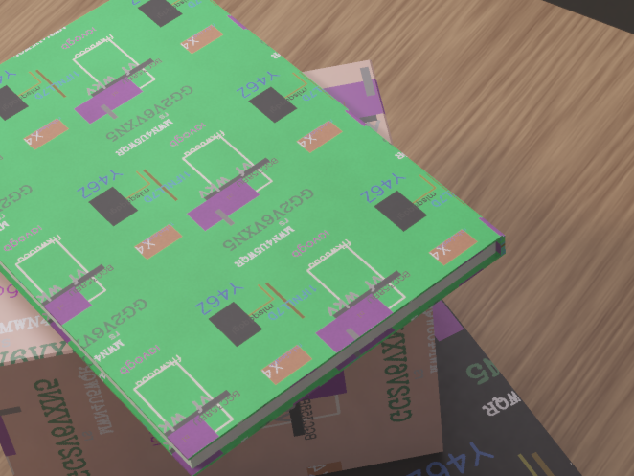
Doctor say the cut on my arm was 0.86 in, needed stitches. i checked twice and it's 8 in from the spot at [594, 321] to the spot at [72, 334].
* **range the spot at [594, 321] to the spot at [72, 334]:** 8 in
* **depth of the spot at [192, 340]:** 18 in
